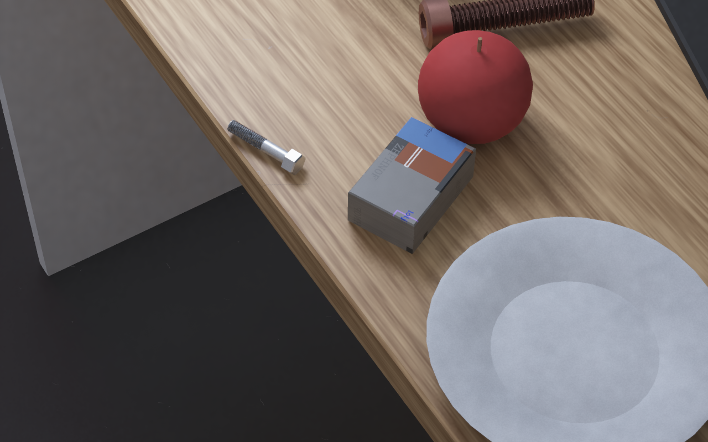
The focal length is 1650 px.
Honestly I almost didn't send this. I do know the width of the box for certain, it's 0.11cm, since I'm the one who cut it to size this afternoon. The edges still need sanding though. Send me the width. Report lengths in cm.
It looks closer to 5cm, so I'd double-check that 0.11cm.
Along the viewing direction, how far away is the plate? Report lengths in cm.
Approximately 90.3cm
